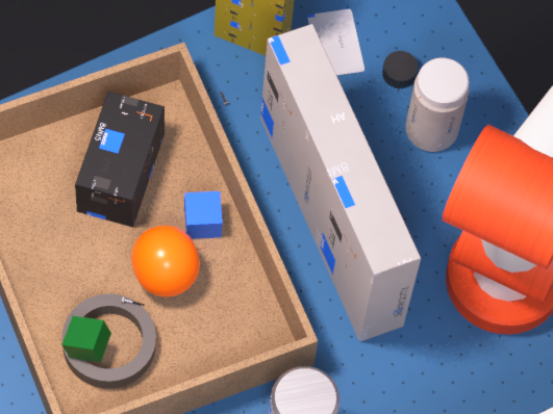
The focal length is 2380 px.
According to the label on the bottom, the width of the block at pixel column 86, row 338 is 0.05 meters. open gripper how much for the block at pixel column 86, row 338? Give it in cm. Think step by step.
True size ≈ 5.0 cm (as stated)
So the width is 5.0 cm.
